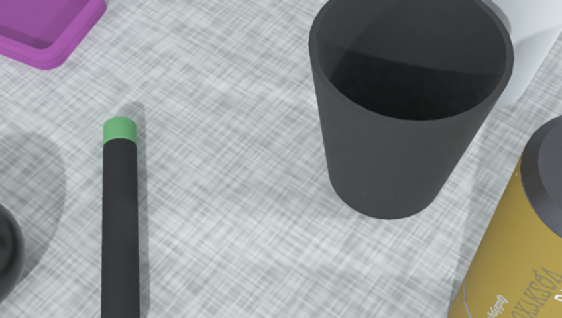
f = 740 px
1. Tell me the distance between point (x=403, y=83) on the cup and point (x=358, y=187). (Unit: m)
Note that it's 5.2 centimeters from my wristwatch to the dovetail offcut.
0.063m.
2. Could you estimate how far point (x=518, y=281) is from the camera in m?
0.244m.
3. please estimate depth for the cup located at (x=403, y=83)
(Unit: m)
0.369m.
